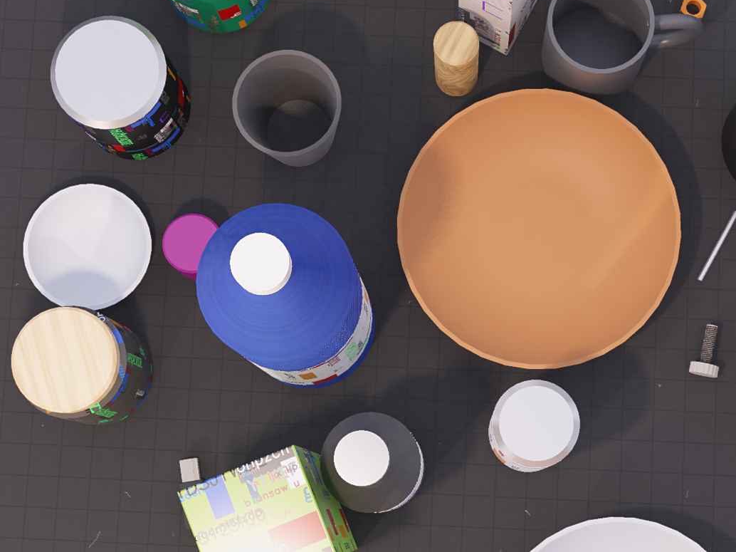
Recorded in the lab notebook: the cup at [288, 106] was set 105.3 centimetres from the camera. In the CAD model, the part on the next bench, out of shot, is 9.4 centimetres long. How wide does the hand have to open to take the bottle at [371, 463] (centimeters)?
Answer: 5.3
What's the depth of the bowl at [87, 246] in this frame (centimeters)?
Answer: 104.1
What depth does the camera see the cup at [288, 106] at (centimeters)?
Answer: 105.3
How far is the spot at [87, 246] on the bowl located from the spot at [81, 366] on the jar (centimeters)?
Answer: 12.8
